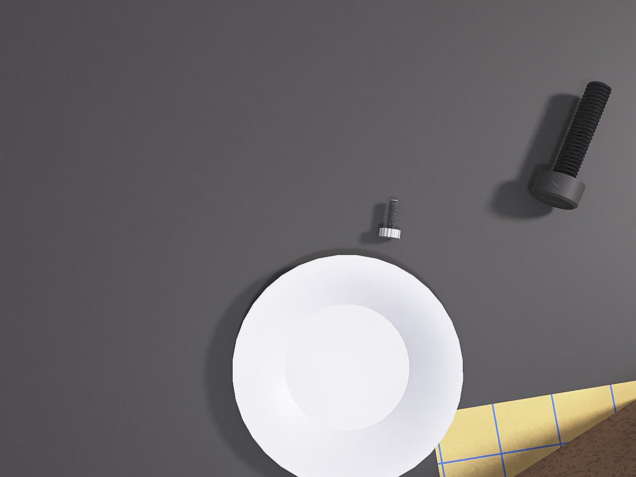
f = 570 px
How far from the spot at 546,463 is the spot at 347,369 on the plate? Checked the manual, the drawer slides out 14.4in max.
roughly 5.6in
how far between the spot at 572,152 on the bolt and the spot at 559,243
The distance is about 2.4in.
